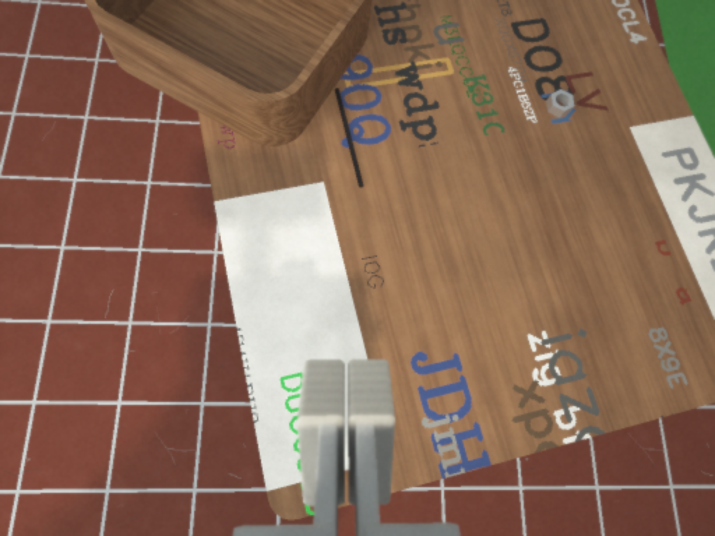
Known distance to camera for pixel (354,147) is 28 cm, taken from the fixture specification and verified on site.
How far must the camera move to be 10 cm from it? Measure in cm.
18 cm
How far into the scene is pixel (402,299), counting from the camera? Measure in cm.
25.8 cm
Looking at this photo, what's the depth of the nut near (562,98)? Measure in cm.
30 cm
